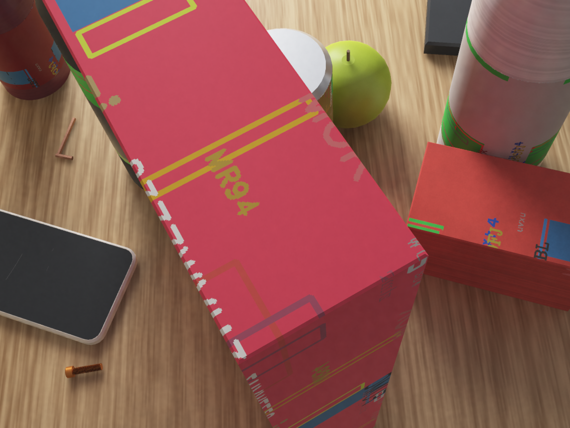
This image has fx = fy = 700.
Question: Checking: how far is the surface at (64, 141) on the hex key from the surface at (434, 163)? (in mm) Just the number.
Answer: 297

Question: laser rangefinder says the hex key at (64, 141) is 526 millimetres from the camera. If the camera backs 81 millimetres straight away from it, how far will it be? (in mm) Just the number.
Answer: 607

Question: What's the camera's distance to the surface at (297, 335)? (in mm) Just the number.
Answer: 170

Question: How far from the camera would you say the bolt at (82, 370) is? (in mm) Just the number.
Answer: 447

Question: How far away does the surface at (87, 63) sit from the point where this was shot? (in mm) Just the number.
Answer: 205

